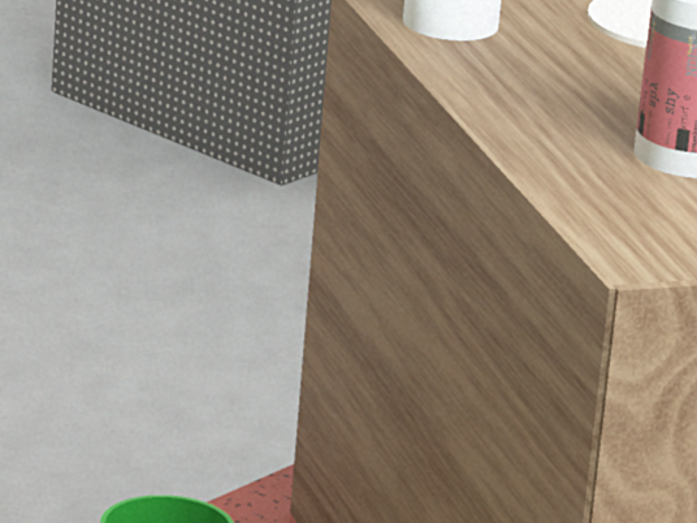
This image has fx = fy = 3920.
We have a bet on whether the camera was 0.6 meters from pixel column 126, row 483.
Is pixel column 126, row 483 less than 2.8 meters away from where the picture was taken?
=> No.
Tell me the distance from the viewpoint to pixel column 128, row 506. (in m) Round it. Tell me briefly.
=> Maybe 2.4 meters.
